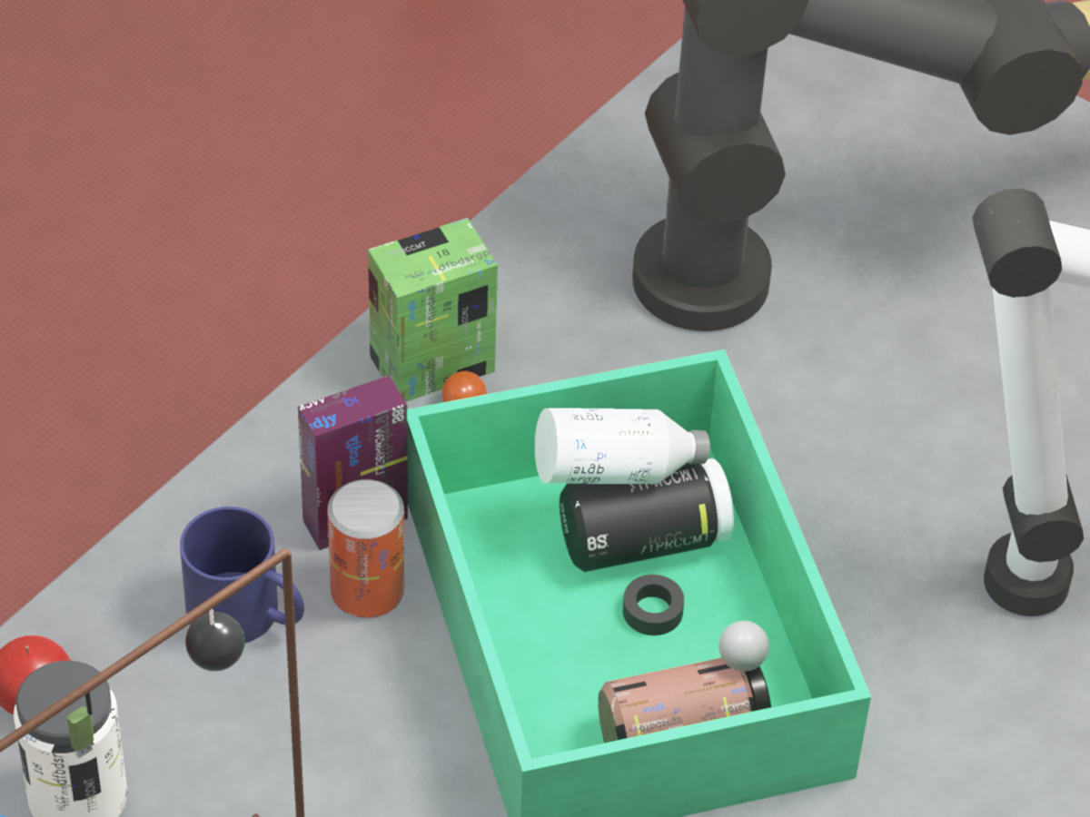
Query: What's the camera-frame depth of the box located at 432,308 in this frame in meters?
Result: I'd say 2.86 metres.
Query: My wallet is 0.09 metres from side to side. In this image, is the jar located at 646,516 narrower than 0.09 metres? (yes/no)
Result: Yes
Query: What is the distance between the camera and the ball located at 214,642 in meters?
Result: I'd say 2.22 metres.
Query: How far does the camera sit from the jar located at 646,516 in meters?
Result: Looks like 2.76 metres.
